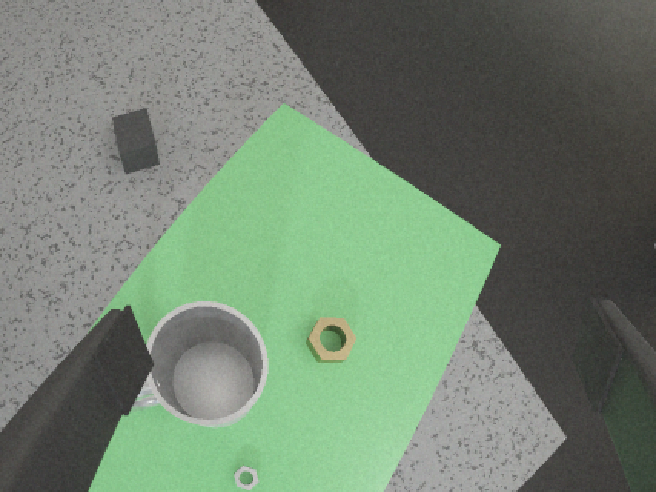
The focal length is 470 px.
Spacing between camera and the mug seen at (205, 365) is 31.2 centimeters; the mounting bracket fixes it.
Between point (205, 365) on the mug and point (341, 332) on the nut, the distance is 10.1 centimeters.
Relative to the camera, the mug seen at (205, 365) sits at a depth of 31.2 centimeters.
